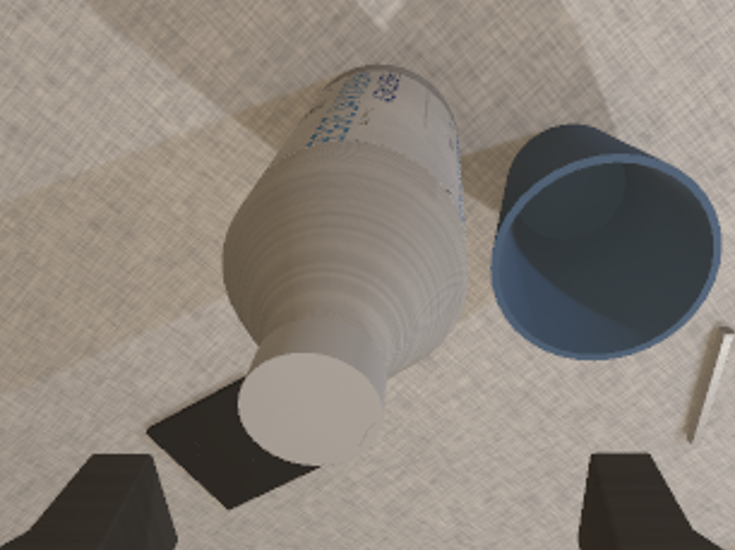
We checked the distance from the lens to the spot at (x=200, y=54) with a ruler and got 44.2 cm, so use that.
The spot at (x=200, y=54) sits 44.2 cm from the camera.
